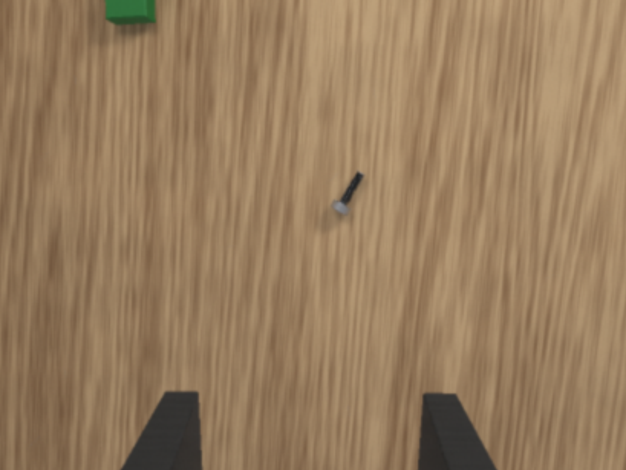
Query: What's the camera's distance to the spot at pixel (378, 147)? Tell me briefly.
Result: 36 centimeters or so.
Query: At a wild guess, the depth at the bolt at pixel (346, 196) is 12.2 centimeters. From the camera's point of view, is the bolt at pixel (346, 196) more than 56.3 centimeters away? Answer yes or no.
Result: No.
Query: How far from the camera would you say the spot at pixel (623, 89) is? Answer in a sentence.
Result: It's roughly 33.3 centimeters from the lens.
